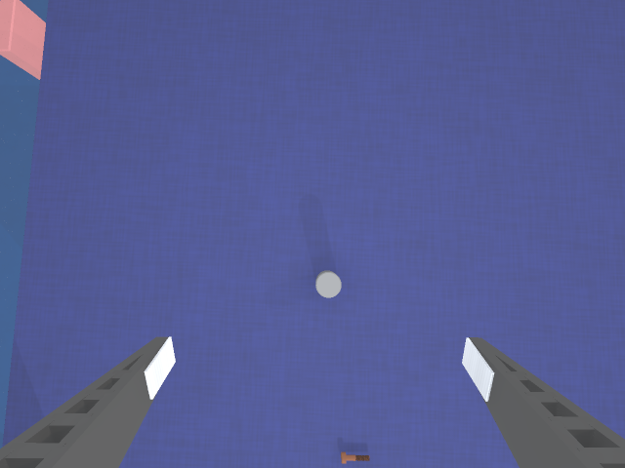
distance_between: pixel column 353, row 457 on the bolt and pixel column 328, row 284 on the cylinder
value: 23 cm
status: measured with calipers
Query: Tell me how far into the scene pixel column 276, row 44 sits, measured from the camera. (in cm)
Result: 46
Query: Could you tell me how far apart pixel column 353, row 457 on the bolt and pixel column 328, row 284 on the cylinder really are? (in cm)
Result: 23
